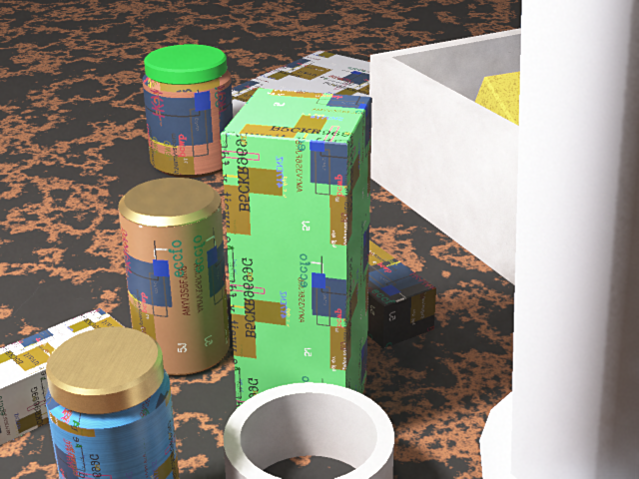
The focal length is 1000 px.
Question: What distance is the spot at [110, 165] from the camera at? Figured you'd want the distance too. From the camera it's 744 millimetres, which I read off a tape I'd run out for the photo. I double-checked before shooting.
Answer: 744 millimetres.

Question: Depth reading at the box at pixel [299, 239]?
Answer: 416 millimetres.

